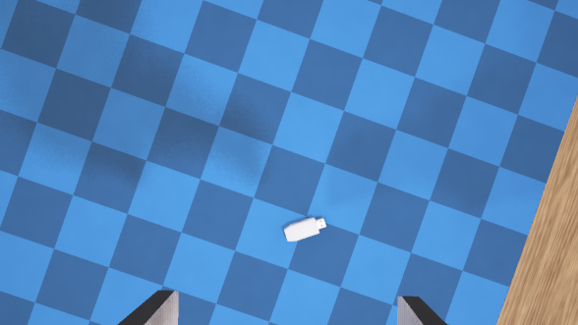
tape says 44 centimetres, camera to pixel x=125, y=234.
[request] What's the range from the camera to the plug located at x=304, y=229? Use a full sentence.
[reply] The camera depth at the plug located at x=304, y=229 is 43.4 centimetres.
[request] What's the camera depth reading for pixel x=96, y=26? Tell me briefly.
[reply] Along the camera's viewing axis, pixel x=96, y=26 is 43.6 centimetres out.
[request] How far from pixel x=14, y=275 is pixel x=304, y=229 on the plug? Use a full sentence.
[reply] The direct distance between pixel x=304, y=229 on the plug and pixel x=14, y=275 works out to 32.4 centimetres.
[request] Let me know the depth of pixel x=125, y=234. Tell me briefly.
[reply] The z-distance from the camera to pixel x=125, y=234 is 44 centimetres.
